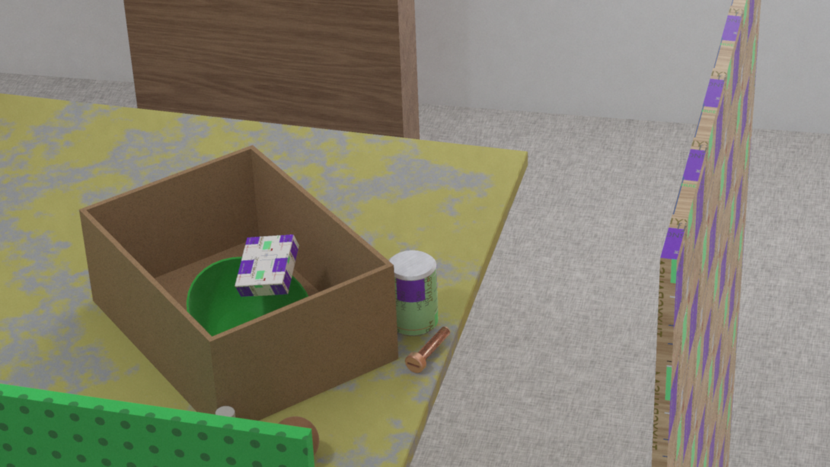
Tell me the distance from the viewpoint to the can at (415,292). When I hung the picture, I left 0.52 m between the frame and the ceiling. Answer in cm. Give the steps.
Physical span ≈ 12.6 cm
Edge pixels: (411, 250), (421, 334)
Apparent span = sqrt((421 - 411)^2 + (334 - 250)^2) = 85 px
Focal length ≈ 2060 px
Distance from the camera = focal length * physical span / apparent span = 2060 * 12.6 / 85 = 305.4 cm
